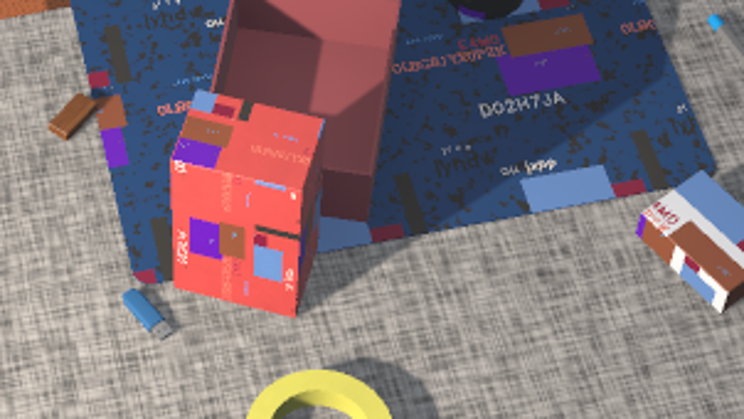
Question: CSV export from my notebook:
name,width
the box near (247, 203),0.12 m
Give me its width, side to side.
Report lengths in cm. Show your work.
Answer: True size: about 12.0 cm (from the question)
No estimate is needed, so the answer is 12.0 cm.
